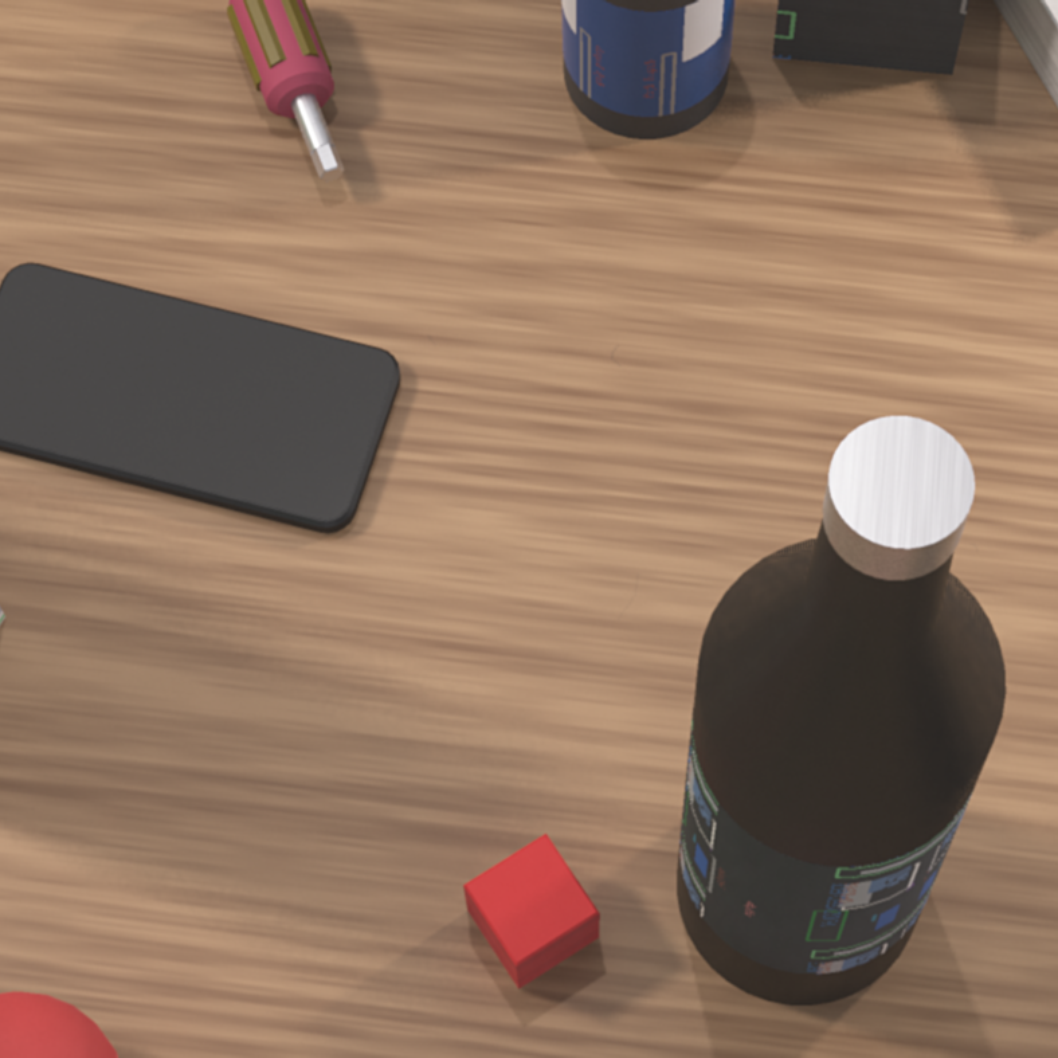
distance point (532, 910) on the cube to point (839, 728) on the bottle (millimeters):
201
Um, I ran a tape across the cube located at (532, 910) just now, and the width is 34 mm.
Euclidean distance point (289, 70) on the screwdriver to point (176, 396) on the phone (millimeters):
131
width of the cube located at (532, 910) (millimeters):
34
